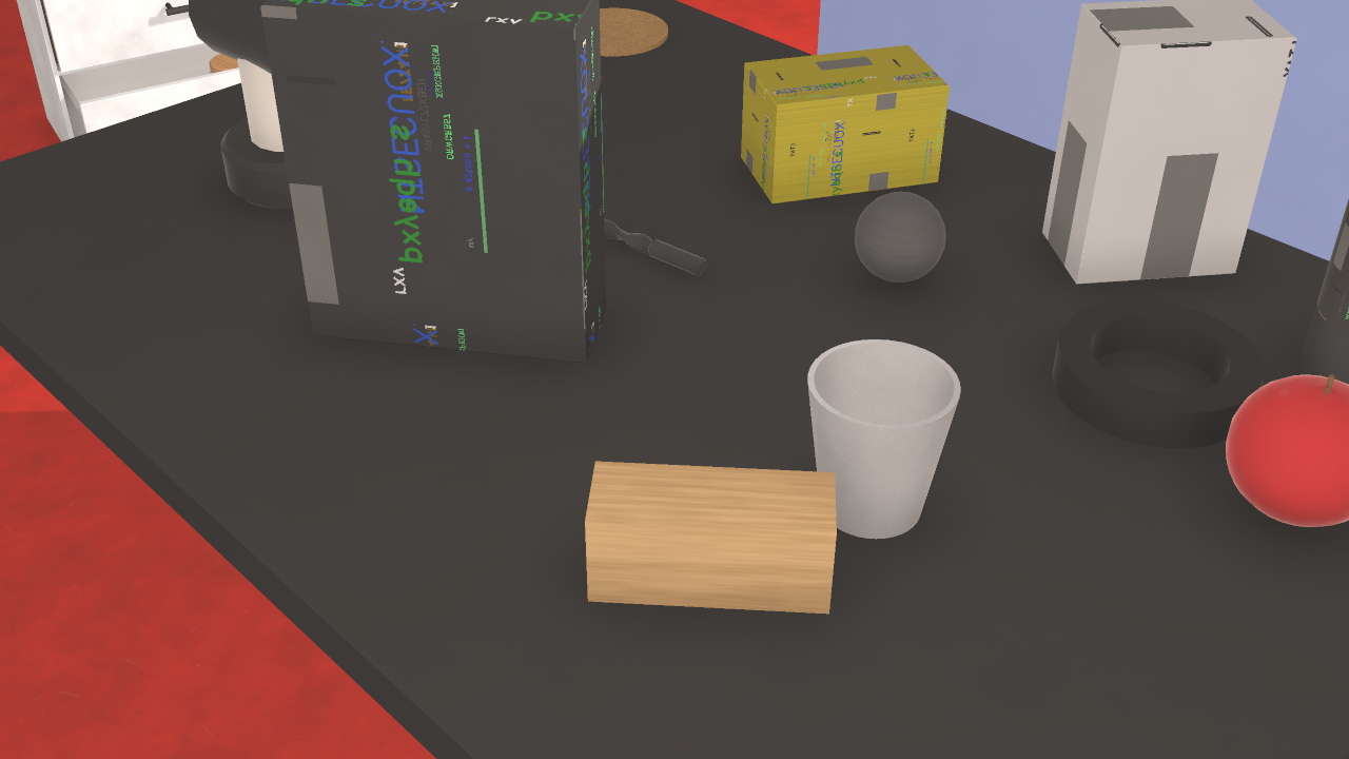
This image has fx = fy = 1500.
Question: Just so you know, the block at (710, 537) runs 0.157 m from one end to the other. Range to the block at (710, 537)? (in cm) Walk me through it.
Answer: Real size ≈ 15.7 cm (given)
Edges: (585, 531), (835, 543)
Apparent size = sqrt((835 - 585)^2 + (543 - 531)^2) = 250 px
Depth = focal length * real size / apparent size = 1500 * 15.7 / 250 = 94.2 cm
